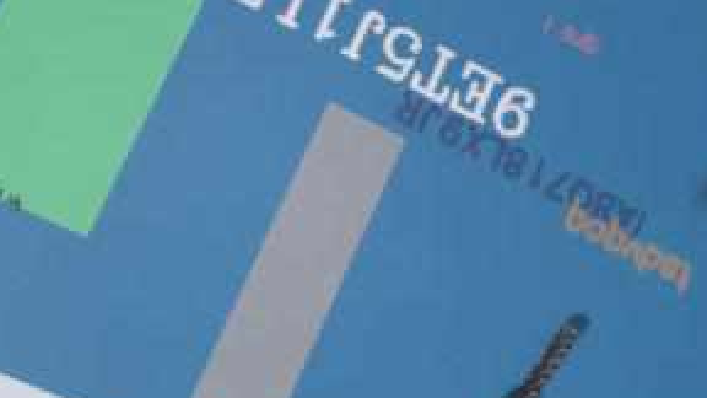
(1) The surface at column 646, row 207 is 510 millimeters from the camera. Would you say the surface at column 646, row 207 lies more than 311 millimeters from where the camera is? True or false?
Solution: True.
